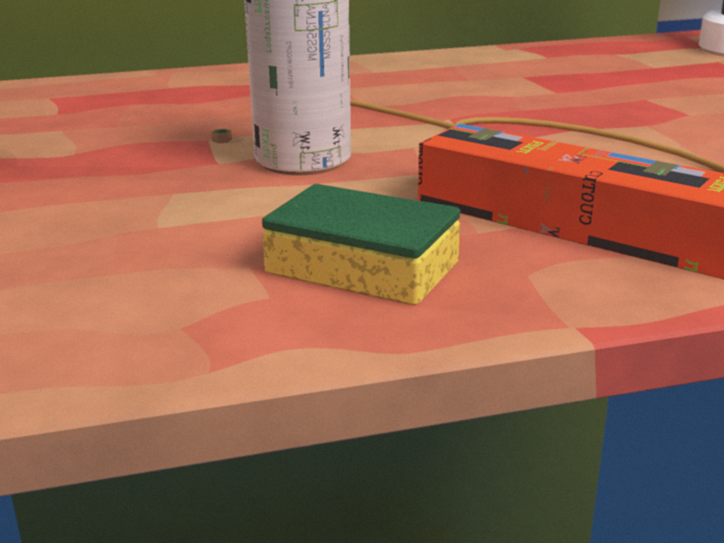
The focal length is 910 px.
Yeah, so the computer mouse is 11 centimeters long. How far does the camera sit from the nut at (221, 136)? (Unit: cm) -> roughly 66.3 centimeters
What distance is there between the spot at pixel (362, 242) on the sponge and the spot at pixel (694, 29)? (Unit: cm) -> roughly 548.7 centimeters
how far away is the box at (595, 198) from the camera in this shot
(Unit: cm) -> roughly 48.4 centimeters
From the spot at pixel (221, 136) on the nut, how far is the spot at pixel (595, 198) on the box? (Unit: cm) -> roughly 29.4 centimeters
